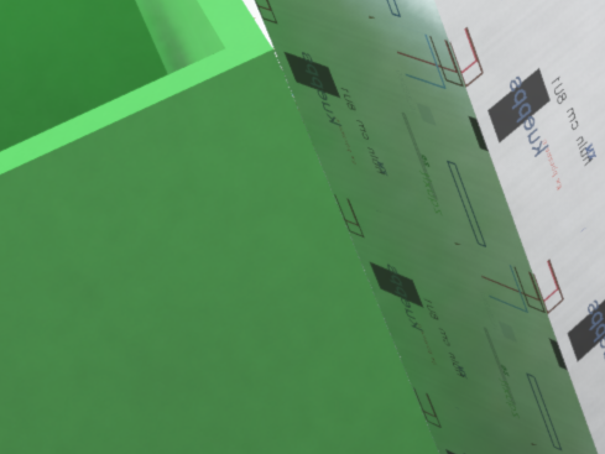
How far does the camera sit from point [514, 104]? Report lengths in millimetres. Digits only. 565
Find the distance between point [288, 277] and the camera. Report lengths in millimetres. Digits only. 486
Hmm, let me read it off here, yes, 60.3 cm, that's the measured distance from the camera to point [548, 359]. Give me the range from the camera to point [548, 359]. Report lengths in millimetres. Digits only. 603
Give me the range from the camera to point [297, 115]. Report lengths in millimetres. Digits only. 469
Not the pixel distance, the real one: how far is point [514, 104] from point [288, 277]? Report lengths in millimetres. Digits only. 99
